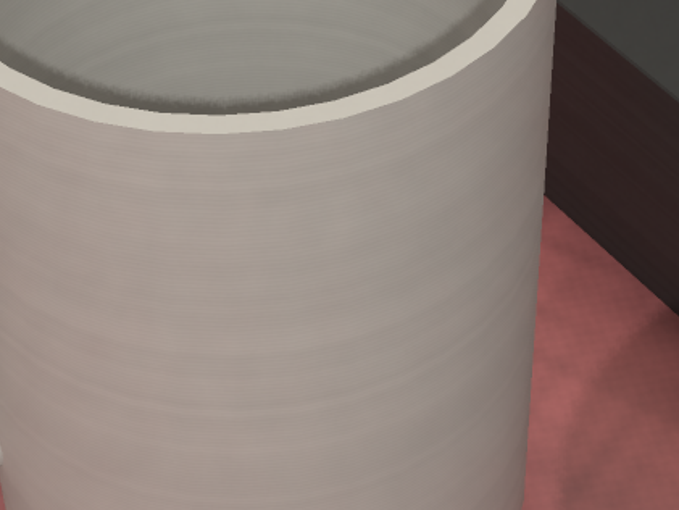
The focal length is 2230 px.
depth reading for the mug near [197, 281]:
0.248 m
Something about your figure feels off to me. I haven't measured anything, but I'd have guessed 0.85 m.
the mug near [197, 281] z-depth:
0.248 m
